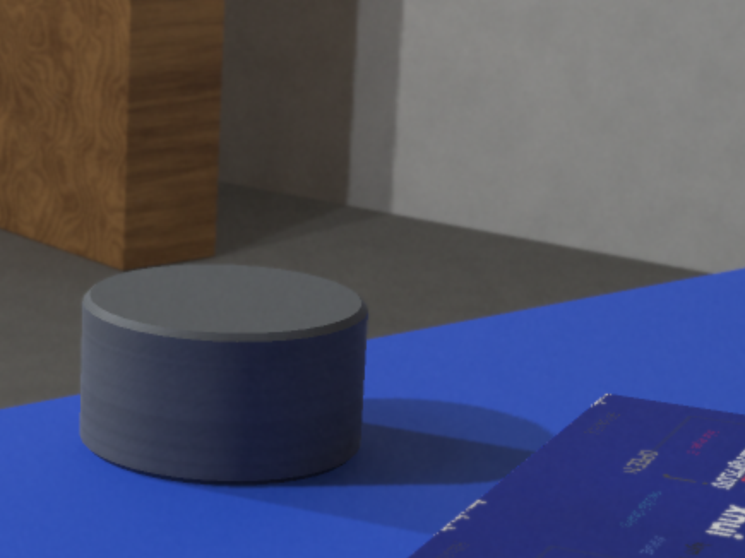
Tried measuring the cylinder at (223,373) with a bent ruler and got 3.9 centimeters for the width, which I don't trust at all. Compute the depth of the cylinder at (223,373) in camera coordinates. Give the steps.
Physical size ≈ 4.5 cm
Opposite edges: (81, 366), (363, 382)
Apparent size = √((363 − 81)² + (382 − 366)²) = 282 px
Focal length ≈ 2630 px
Depth = focal length × physical size ÷ apparent size = 2630 × 4.5 ÷ 282 = 42.0 cm
